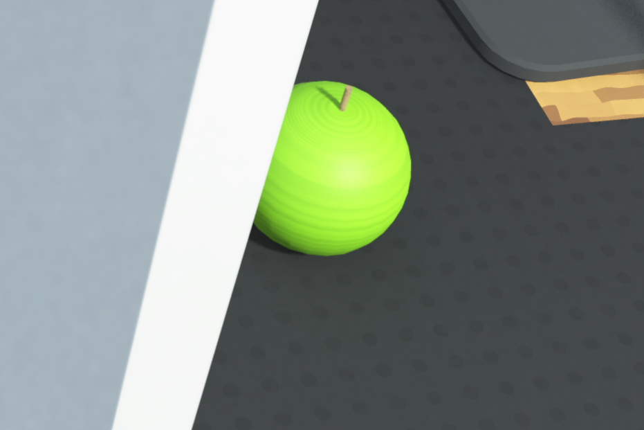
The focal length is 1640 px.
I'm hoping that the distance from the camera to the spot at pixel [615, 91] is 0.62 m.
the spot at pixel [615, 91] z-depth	0.717 m
